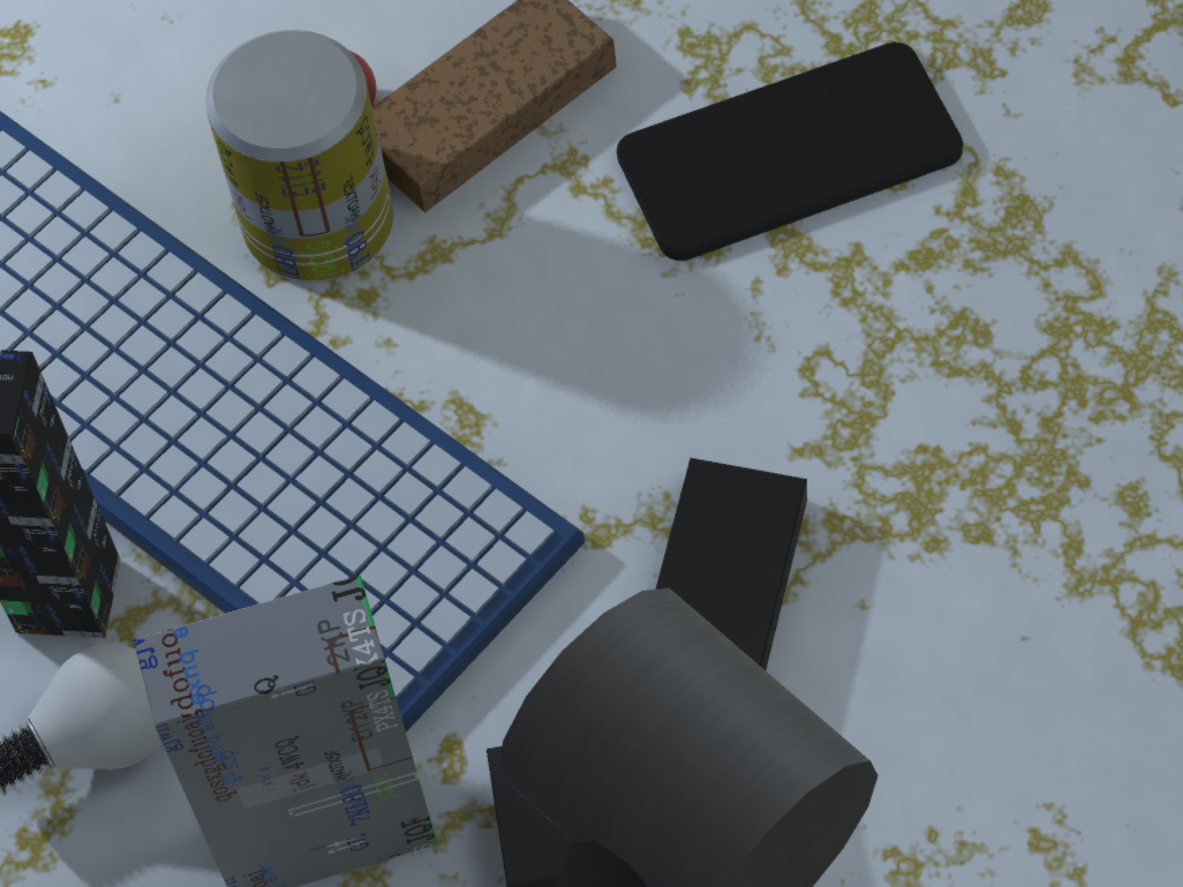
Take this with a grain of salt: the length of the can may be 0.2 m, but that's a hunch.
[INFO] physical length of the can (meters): 0.12
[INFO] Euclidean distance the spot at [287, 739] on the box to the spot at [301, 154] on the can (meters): 0.31
